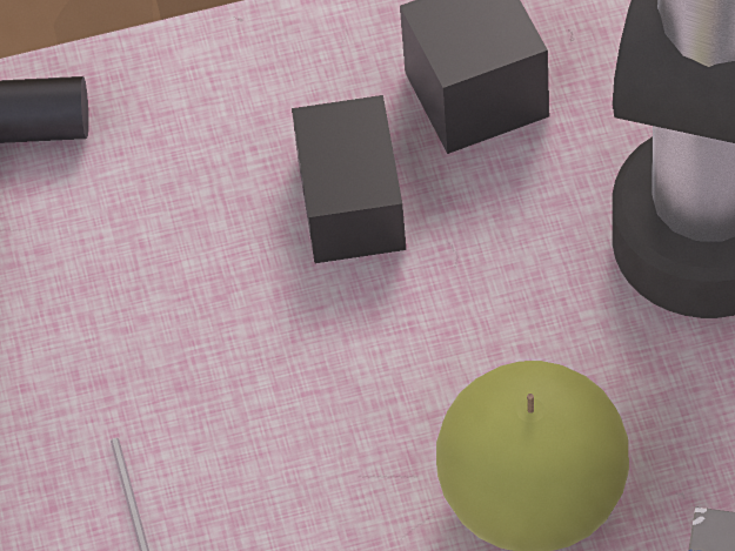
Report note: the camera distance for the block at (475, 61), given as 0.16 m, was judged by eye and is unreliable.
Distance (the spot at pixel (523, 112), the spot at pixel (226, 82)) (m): 0.13
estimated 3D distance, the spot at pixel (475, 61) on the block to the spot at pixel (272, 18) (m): 0.12
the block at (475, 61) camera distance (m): 1.5
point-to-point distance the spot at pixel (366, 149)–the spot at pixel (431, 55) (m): 0.05
